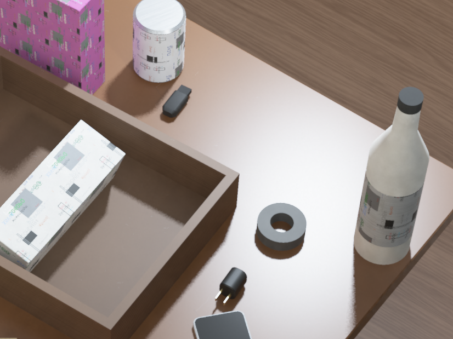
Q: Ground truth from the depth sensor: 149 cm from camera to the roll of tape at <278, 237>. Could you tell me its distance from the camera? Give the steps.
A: Distance = 149.0 cm (given)
There's nothing to calculate: the depth is 149.0 cm.
